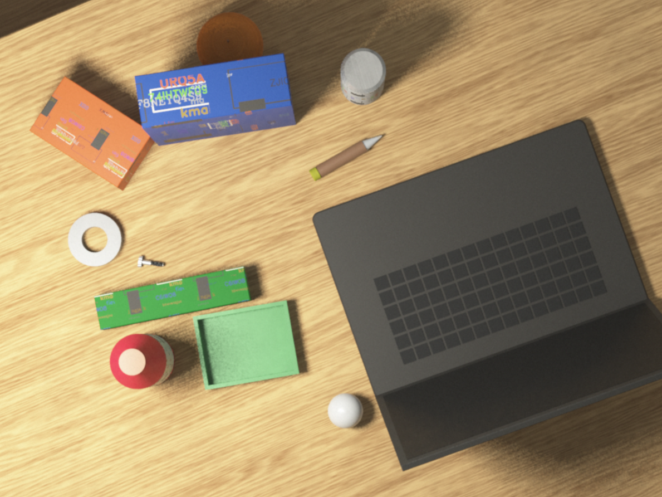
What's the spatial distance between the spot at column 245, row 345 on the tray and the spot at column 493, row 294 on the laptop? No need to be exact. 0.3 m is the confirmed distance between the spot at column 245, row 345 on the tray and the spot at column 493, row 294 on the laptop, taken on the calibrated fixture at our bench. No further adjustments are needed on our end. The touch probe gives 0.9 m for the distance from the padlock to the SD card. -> 0.3 m.
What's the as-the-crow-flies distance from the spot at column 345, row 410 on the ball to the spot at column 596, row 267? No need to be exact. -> 0.3 m.
